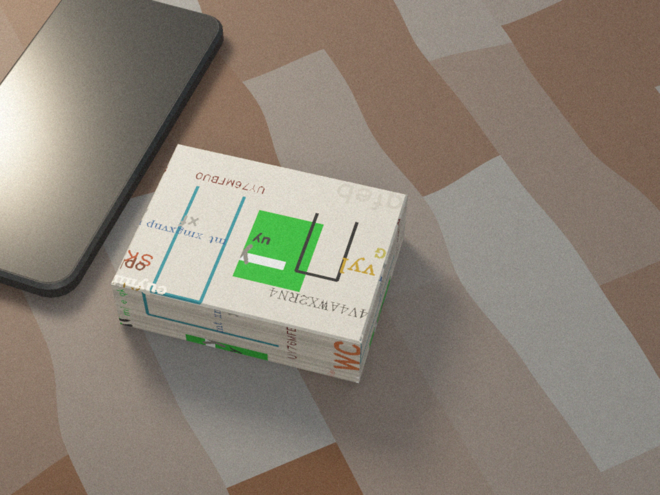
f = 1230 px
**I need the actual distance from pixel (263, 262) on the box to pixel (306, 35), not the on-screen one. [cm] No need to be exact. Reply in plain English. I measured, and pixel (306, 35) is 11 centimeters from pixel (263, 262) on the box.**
From what you told me, 11 centimeters.

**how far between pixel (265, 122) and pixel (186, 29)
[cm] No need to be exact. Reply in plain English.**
It comes to 4 centimeters.

